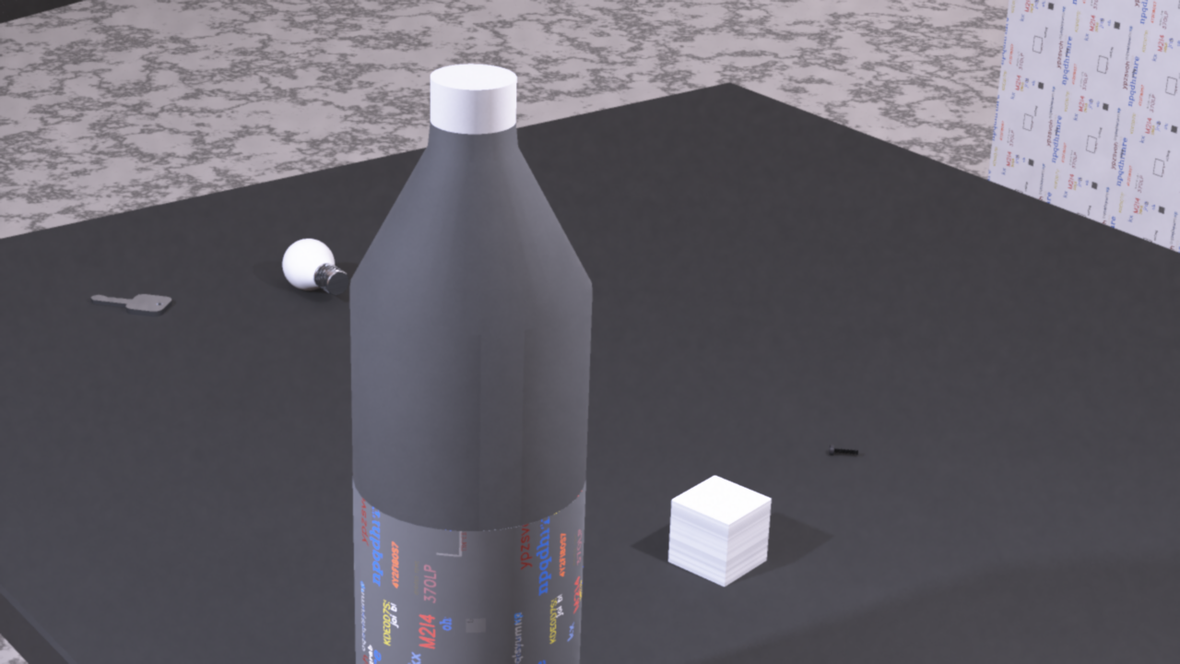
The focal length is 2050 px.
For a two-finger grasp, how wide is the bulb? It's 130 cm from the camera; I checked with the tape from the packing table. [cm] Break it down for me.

Depth = 130.0 cm (from the question)
Endpoints: (294, 285), (333, 257)
Span in pixels = sqrt((333 - 294)^2 + (285 - 257)^2) = 48 px
True span = depth * span in pixels / focal length = 130.0 * 48 / 2050 = 3.0 cm
